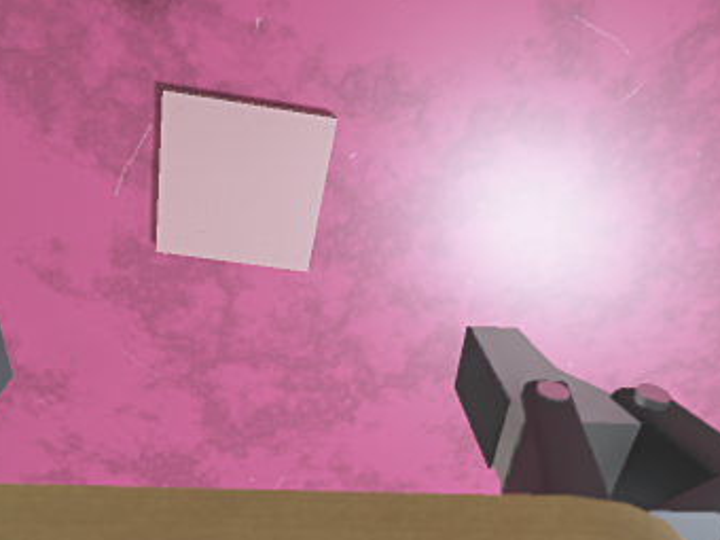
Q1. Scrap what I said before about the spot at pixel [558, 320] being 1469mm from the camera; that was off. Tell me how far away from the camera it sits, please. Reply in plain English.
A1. It's roughly 284mm from the lens.

